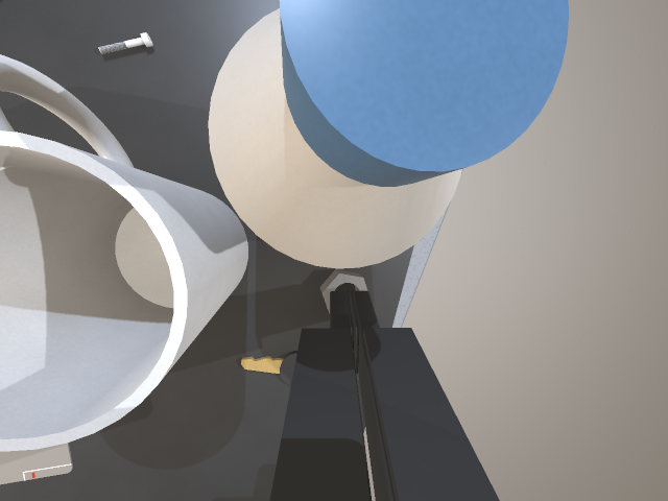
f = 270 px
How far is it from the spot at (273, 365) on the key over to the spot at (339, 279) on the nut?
~6.9 centimetres
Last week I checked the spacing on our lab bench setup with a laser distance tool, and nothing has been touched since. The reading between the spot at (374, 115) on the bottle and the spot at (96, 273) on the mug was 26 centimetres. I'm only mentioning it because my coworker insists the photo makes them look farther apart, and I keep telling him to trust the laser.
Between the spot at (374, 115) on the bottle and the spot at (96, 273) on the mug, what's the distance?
26 centimetres
